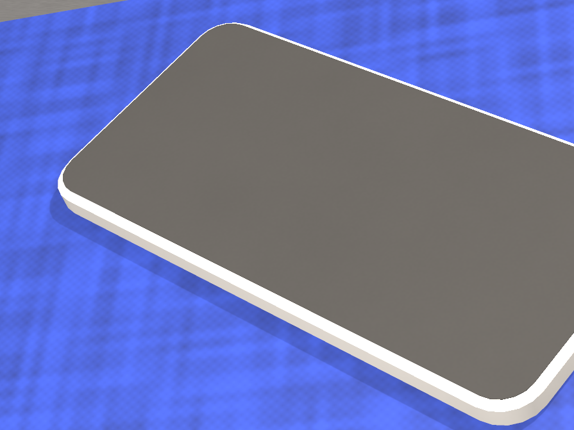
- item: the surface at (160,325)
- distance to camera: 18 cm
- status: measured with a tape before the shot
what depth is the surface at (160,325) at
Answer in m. 0.18 meters
